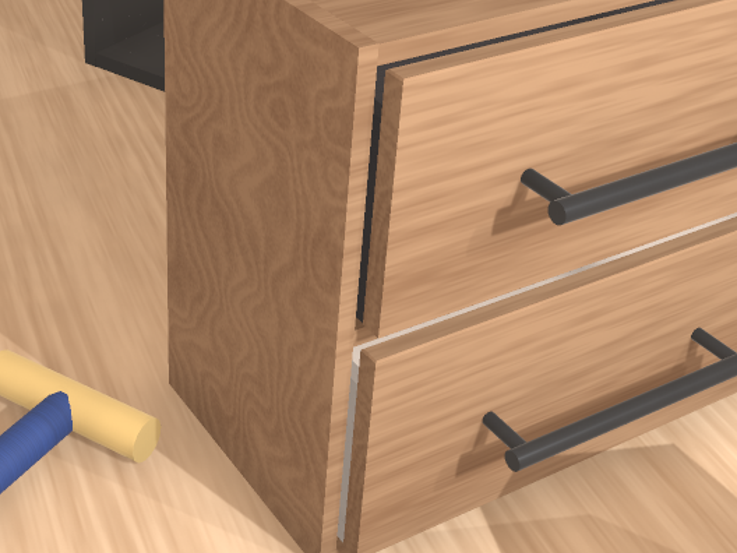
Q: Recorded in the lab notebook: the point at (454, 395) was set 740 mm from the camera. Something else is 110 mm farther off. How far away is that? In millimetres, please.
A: 850
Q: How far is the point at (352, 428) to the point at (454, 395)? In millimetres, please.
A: 63
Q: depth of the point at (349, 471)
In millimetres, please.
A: 749
